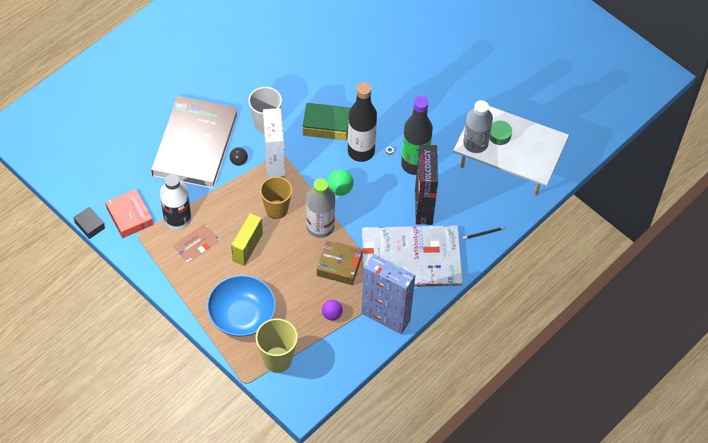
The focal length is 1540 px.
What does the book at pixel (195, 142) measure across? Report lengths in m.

approx. 0.14 meters

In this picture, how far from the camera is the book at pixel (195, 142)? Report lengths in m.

approx. 3.35 meters

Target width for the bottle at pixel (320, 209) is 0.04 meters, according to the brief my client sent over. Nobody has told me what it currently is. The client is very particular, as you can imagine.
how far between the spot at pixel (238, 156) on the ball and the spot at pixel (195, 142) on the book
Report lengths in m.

approx. 0.11 meters

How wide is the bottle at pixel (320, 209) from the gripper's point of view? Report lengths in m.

approx. 0.06 meters

